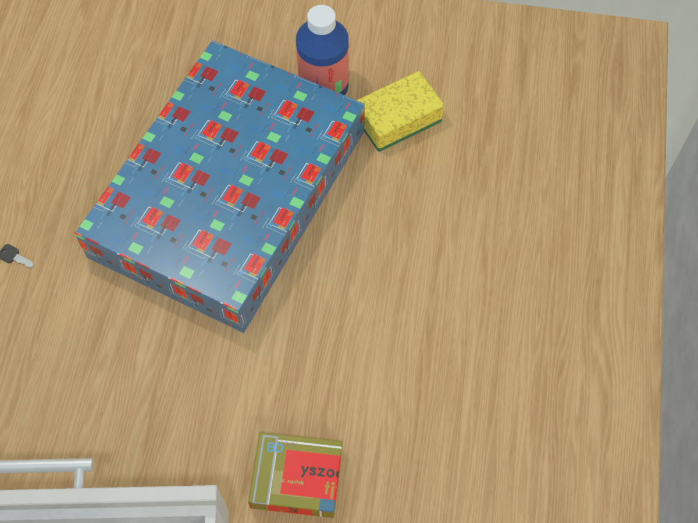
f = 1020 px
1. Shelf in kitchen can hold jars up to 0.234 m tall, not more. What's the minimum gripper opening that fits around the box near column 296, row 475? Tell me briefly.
The box near column 296, row 475 has a width of 0.08 m.
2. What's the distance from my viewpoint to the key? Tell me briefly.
The range from the camera to the key is 1.088 m.
